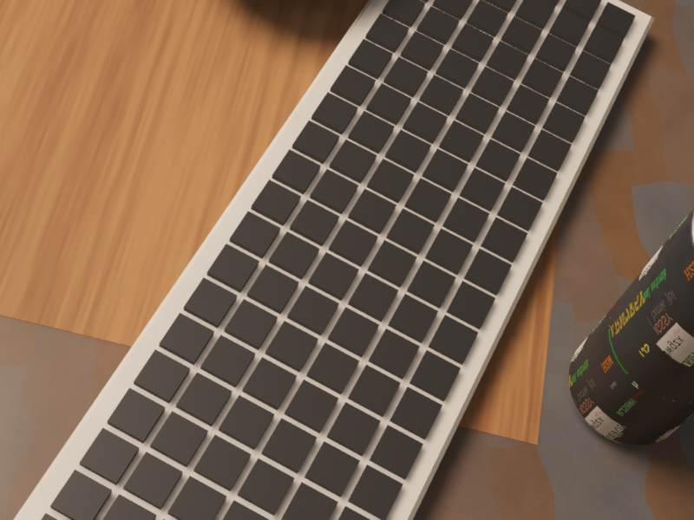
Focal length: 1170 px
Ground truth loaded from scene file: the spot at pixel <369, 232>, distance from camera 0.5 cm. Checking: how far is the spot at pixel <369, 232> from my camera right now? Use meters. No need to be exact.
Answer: I think there's been a mix-up: it looks like 0.5 meters, not 0.5 cm.
